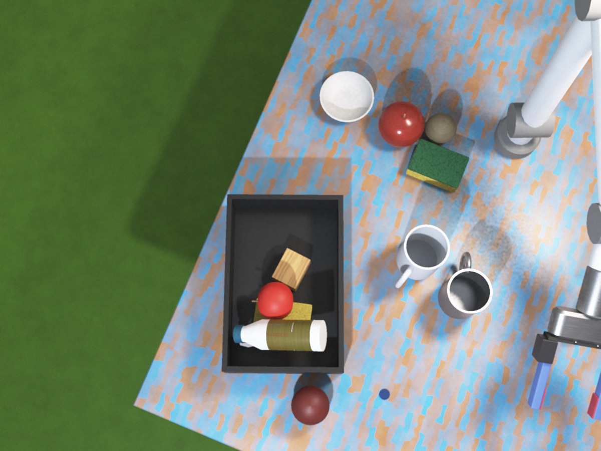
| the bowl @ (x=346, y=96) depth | 143 cm |
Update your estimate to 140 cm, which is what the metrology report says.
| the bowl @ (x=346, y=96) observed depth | 140 cm |
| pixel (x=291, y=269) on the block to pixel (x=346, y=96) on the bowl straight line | 34 cm |
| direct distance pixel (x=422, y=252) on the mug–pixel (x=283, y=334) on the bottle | 30 cm |
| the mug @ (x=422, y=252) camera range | 133 cm |
